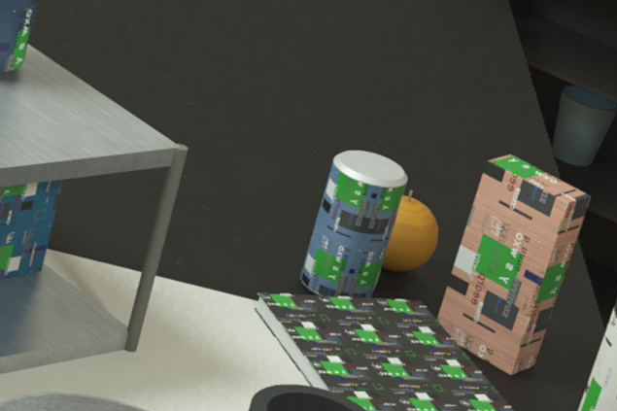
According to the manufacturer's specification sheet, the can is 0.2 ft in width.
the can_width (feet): 0.2
